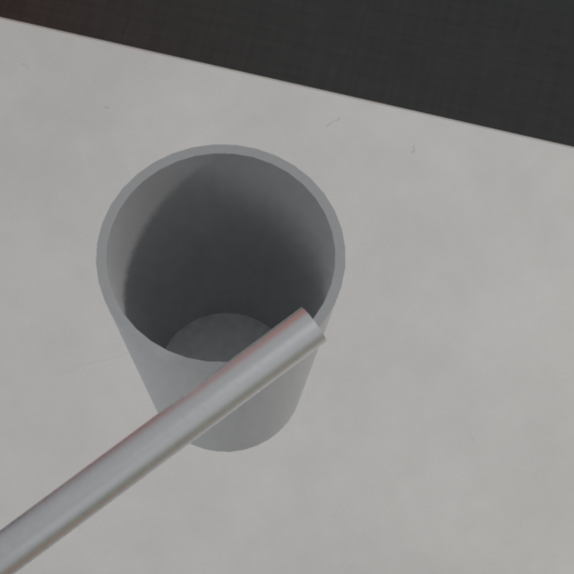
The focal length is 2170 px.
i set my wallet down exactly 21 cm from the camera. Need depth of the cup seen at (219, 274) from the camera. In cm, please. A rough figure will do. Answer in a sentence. Measured from the camera, the cup seen at (219, 274) is 71 cm away.
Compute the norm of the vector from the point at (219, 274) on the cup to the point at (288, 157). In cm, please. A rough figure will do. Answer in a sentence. The vector from the point at (219, 274) on the cup to the point at (288, 157) has a length of 24 cm.
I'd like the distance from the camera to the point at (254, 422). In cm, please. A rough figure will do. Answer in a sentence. The distance between the lens and the point at (254, 422) is 68 cm.
